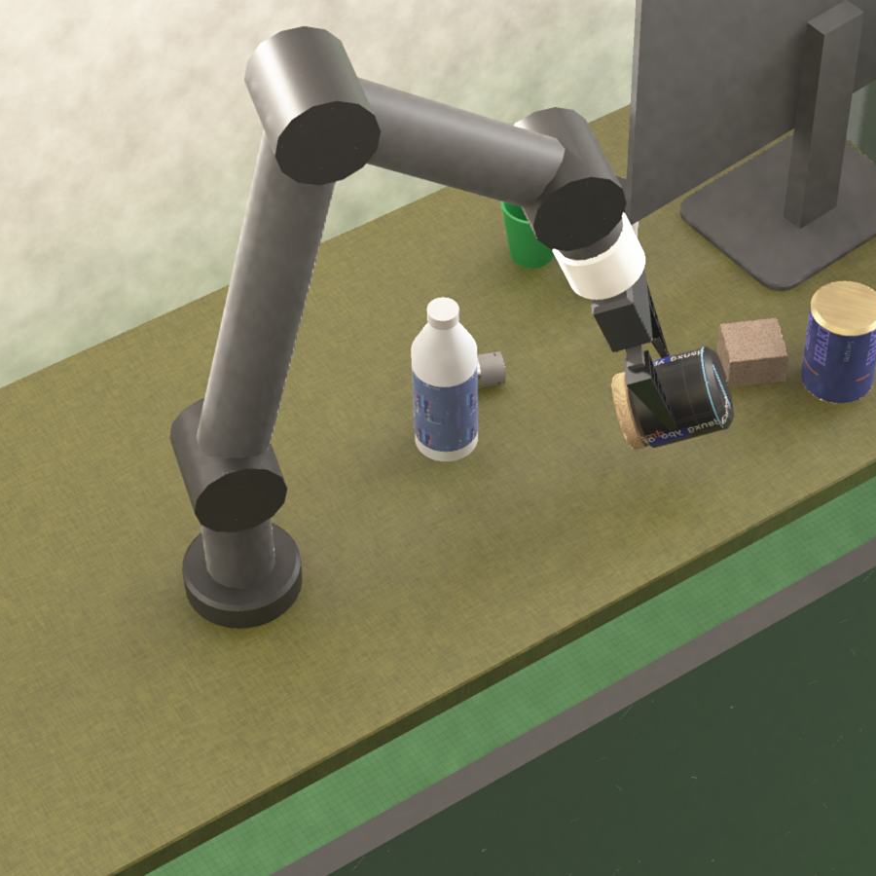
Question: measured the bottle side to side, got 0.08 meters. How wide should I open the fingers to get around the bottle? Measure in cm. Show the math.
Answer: Actual size ≈ 8.0 cm (as stated)
No estimate is needed, so the answer is 8.0 cm.
